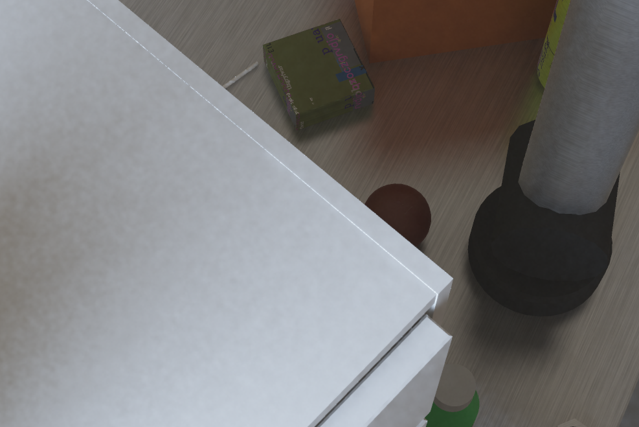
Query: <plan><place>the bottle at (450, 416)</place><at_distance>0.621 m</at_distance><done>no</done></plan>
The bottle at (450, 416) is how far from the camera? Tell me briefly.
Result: Measured from the camera, the bottle at (450, 416) is 0.793 m away.
